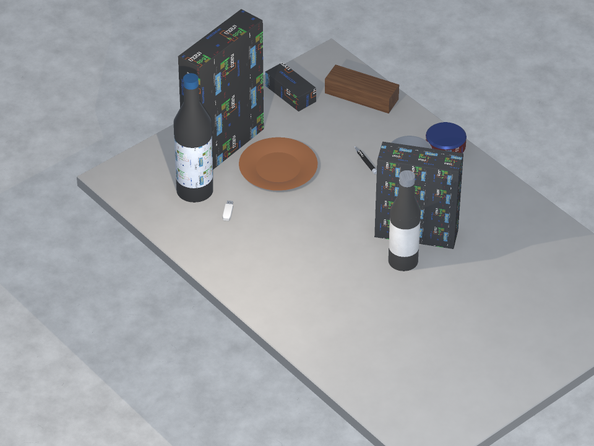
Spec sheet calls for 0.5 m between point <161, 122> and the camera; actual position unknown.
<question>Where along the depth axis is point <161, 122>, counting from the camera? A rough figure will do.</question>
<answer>~6 m.</answer>
